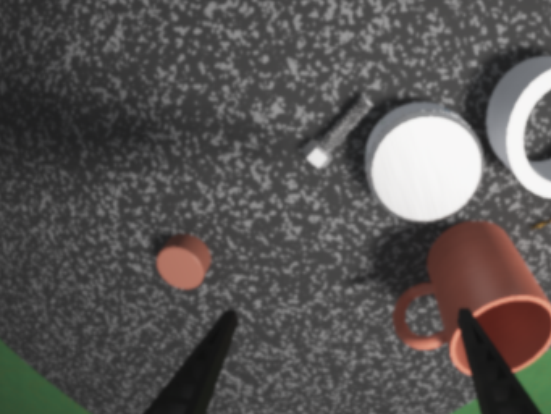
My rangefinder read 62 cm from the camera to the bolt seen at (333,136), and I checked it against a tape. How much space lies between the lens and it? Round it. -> 62 cm.
